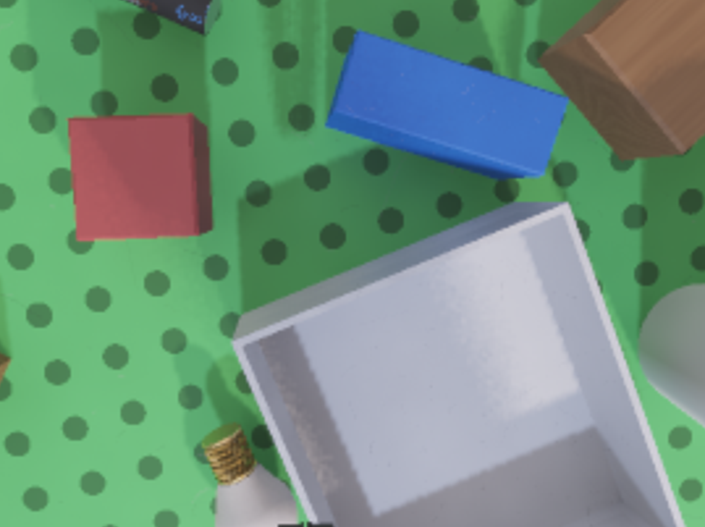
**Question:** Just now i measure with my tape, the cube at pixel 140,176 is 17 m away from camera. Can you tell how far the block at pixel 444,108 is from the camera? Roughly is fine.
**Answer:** 18 cm

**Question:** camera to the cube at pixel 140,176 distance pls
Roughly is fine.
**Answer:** About 17 cm, going by the photo. Is 17 m a typo?

